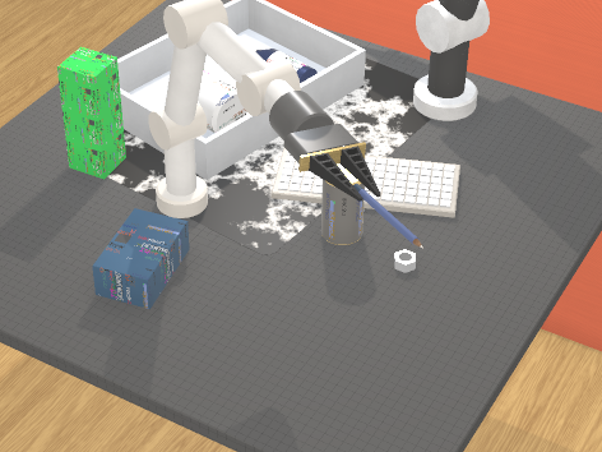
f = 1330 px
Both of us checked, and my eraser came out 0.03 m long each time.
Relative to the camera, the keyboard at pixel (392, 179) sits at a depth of 2.2 m.
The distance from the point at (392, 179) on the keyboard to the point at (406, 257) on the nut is 0.19 m.
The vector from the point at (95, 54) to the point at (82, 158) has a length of 0.18 m.
